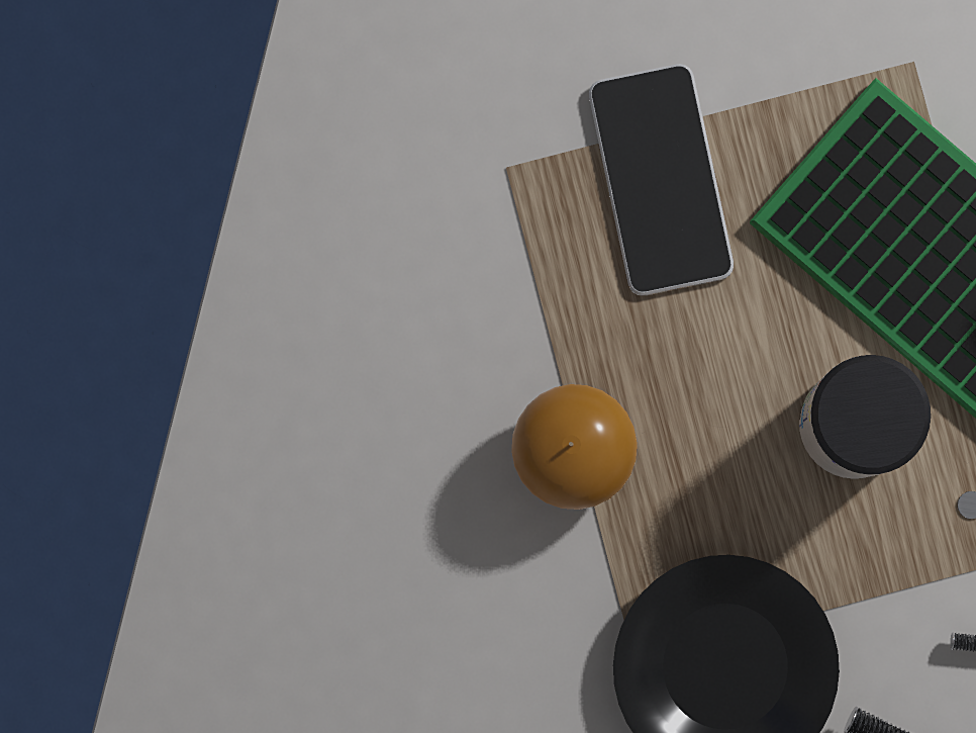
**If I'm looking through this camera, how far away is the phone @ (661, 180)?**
123.1cm

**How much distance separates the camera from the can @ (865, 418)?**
111.9cm

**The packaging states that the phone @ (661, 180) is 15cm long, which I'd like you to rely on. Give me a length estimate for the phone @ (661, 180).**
15cm

